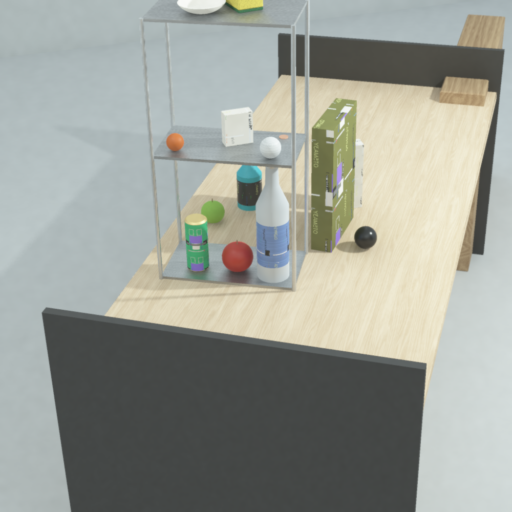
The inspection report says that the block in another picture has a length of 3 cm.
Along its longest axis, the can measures 14 cm.
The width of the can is 5 cm.
